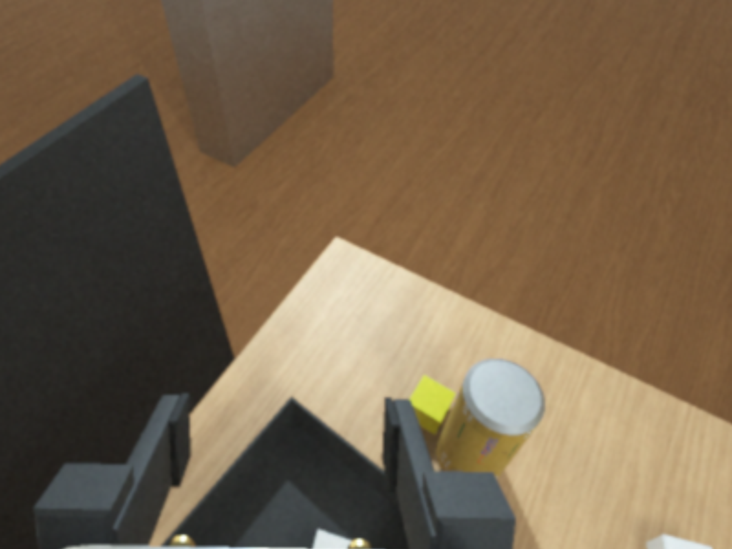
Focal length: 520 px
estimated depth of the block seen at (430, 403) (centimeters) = 47.3
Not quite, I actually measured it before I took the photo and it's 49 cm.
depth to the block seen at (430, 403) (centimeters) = 49
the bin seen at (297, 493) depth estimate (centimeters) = 46.5
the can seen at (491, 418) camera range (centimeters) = 37.2
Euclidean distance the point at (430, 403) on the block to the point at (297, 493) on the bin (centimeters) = 14
